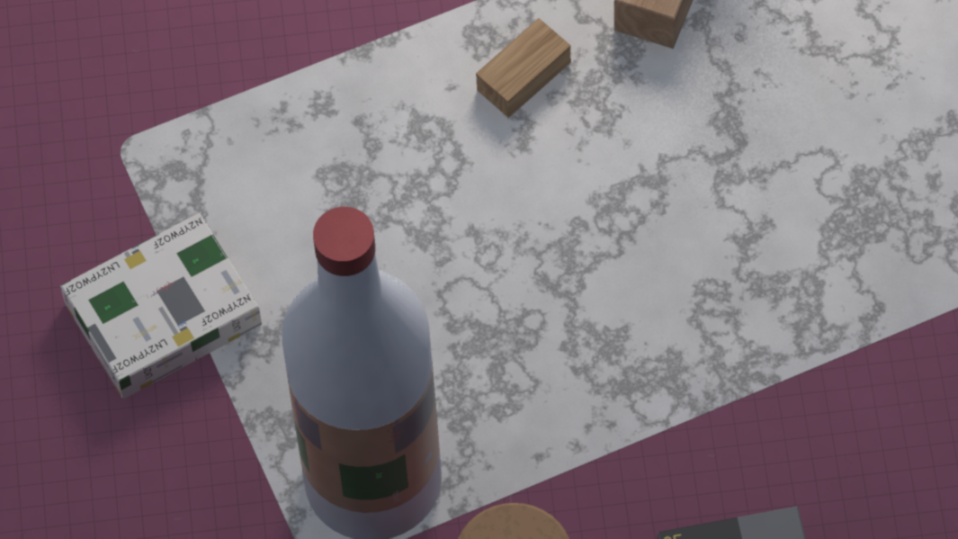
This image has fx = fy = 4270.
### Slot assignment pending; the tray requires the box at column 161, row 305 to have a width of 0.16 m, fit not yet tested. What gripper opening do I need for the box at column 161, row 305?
0.09 m

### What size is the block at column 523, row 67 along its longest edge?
0.06 m

